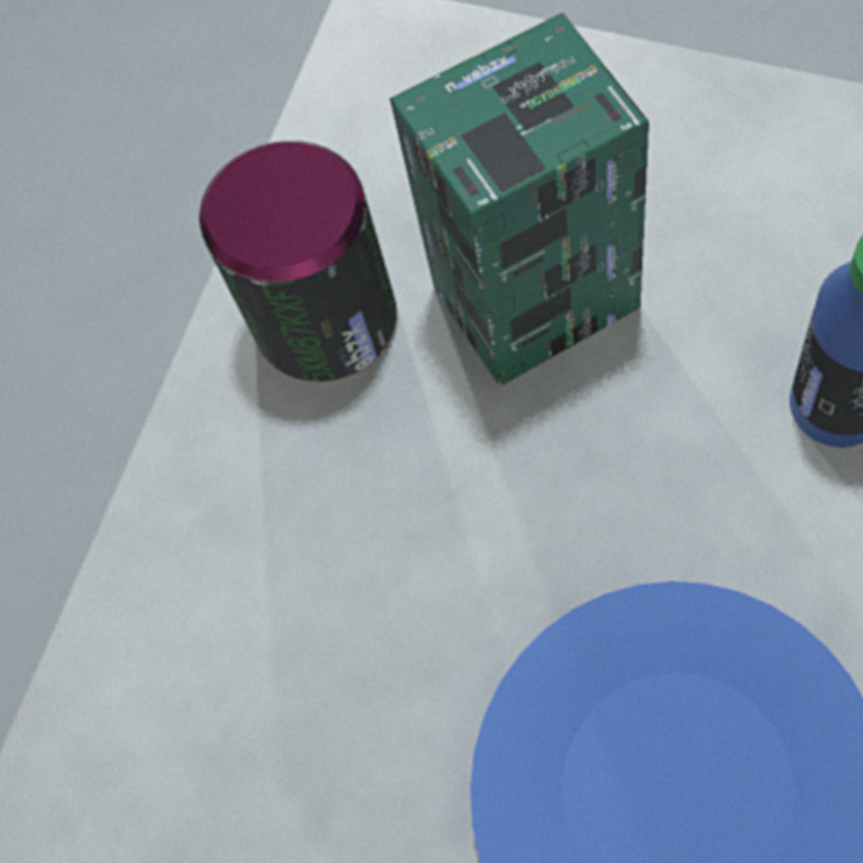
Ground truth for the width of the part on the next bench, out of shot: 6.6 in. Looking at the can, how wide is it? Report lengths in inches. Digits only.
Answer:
2.8
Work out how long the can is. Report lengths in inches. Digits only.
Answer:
4.9
